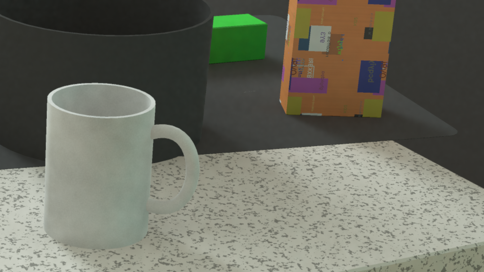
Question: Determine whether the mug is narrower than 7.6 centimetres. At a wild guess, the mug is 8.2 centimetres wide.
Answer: No

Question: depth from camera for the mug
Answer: Roughly 97.4 centimetres

